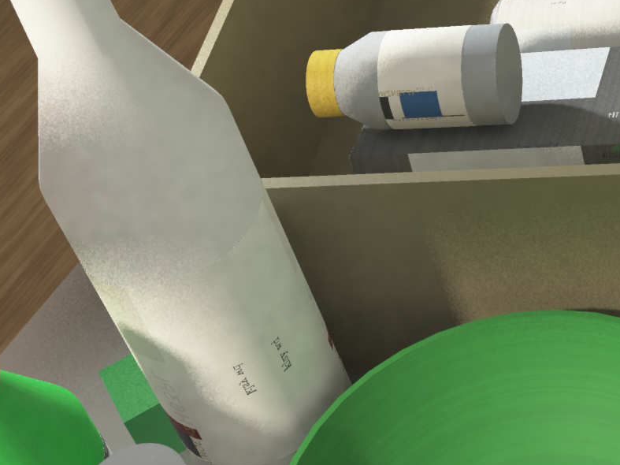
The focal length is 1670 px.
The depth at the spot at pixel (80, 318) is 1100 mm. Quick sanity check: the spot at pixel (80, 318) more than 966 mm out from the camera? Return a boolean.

True

